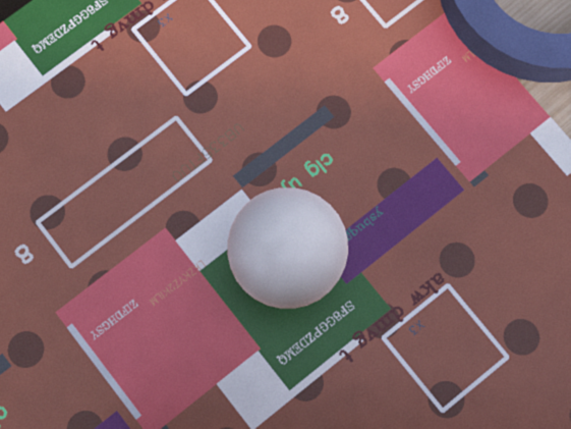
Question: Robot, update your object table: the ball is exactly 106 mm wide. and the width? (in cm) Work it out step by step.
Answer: Real size = 10.6 cm (from the question)
There's nothing to calculate: the width is 10.6 cm.
